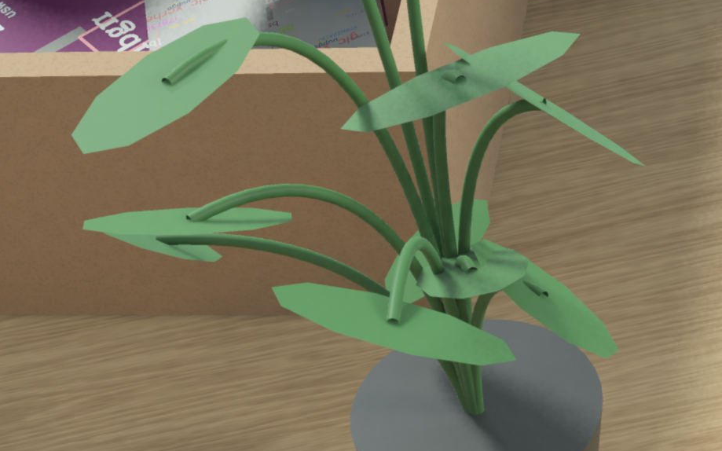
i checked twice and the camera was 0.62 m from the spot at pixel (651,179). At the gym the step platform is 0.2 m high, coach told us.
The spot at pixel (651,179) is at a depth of 0.62 m.
